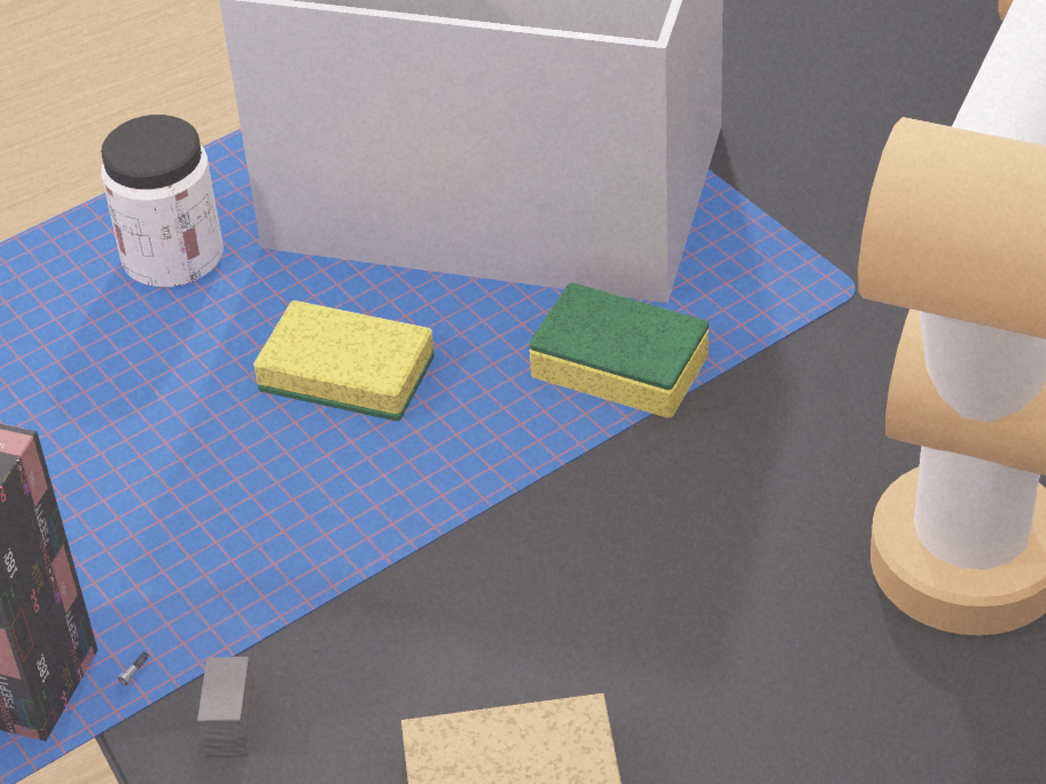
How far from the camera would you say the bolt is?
The distance from the camera to the bolt is 4.6 ft.
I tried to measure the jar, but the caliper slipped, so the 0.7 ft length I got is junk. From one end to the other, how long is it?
The longest visible dimension of the jar is 0.4 ft.
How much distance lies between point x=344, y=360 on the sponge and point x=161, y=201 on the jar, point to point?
Measured in 3D, the distance from point x=344, y=360 on the sponge to point x=161, y=201 on the jar is 0.6 ft.
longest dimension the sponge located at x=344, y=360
The span of the sponge located at x=344, y=360 along its longest direction is 0.4 ft.
